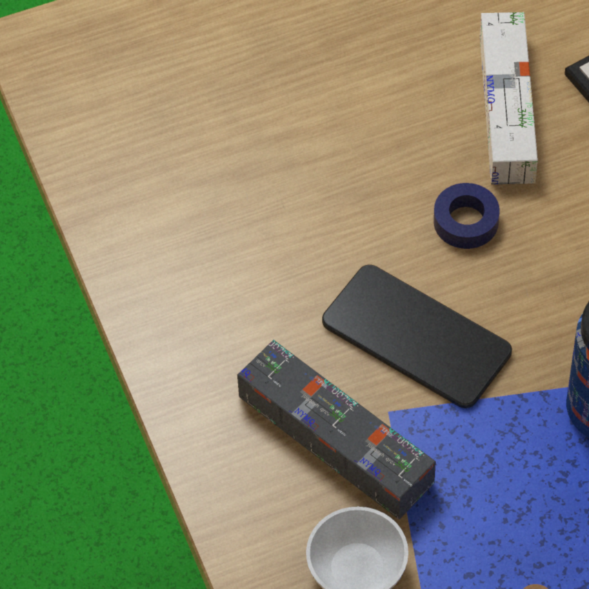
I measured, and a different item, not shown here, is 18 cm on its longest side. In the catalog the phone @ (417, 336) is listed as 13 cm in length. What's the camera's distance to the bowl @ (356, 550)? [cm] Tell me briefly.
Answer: 167 cm.
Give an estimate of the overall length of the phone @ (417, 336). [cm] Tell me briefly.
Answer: It's 13 cm long.
